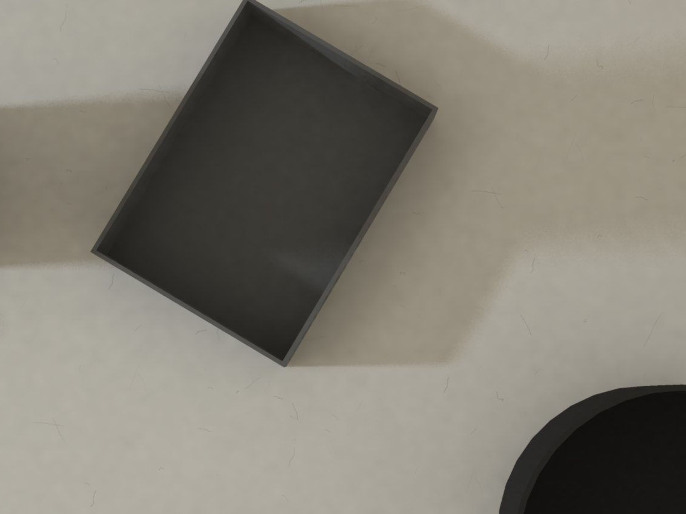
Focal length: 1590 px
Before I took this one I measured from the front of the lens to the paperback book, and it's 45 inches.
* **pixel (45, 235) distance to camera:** 35 inches
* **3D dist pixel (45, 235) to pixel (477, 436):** 10 inches
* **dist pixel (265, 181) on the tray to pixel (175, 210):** 2 inches
